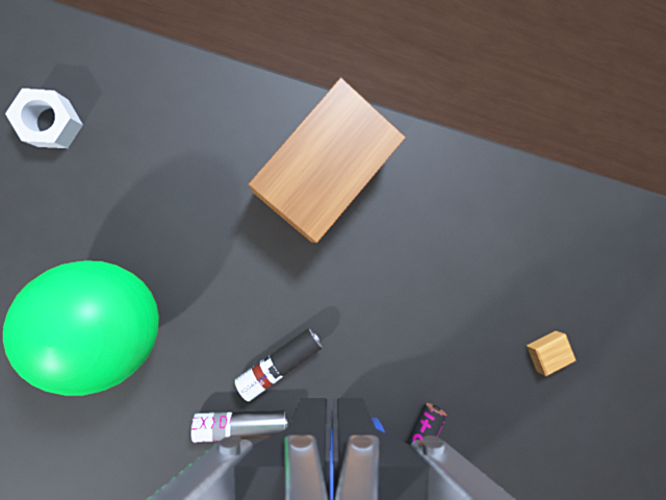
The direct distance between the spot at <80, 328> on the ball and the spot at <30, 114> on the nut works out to 12 cm.
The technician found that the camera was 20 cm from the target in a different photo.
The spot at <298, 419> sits 10 cm from the camera.
